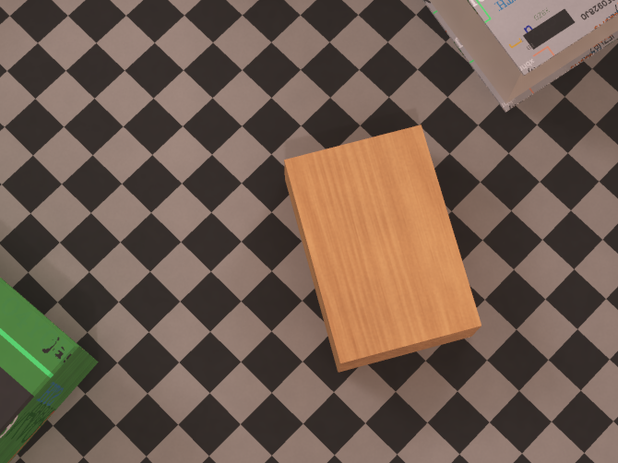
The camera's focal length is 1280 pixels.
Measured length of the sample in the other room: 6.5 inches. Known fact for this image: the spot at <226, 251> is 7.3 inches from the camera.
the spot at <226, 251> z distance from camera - 7.3 inches.
